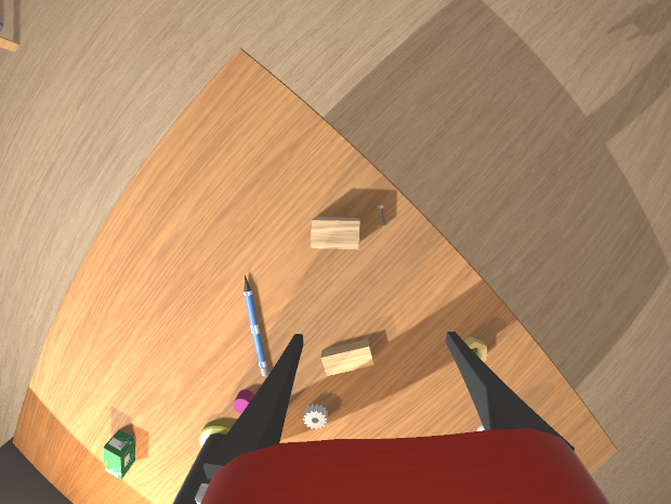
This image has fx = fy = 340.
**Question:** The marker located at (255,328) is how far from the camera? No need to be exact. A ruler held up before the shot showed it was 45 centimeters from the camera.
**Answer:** 45 centimeters

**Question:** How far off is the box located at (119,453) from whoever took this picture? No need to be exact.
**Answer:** 45 centimeters

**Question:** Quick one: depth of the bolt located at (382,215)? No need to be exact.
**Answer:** 43 centimeters

